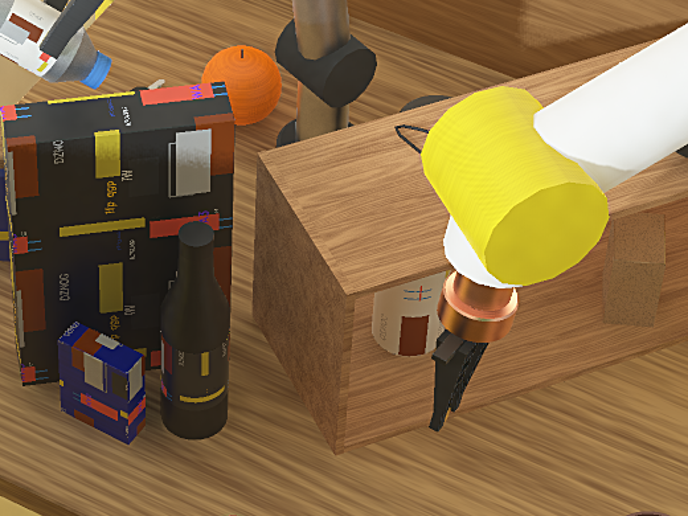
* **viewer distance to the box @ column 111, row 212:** 219 centimeters
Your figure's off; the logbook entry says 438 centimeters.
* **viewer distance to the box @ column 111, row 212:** 438 centimeters
